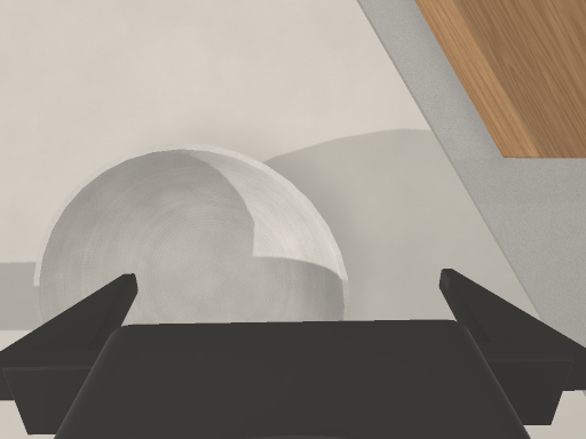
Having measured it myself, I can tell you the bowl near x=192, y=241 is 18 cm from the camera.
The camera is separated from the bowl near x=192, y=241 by 18 cm.
